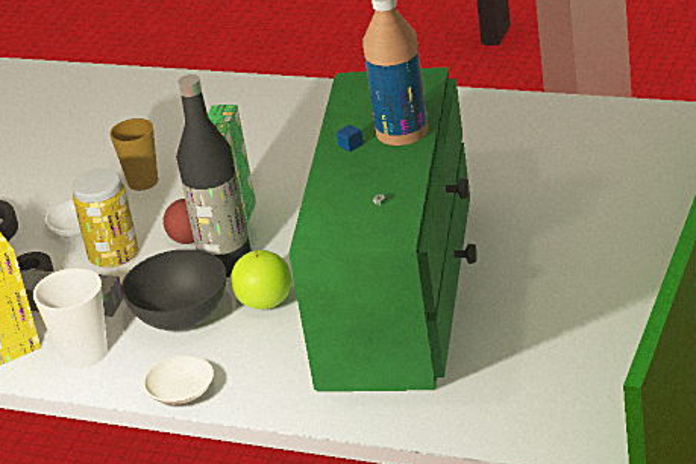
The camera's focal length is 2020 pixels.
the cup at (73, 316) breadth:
0.08 m
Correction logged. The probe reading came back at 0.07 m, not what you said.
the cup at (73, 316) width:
0.07 m
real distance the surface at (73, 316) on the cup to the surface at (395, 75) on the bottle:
0.46 m
